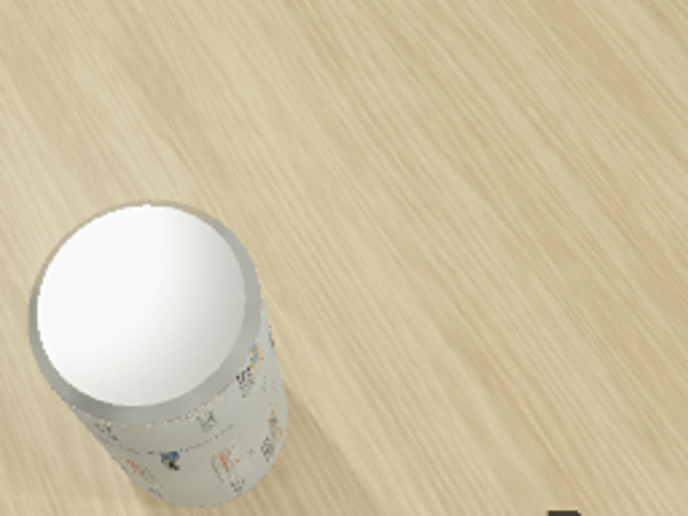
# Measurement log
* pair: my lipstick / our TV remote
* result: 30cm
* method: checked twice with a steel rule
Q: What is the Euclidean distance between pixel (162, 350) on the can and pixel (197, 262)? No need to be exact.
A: 3cm
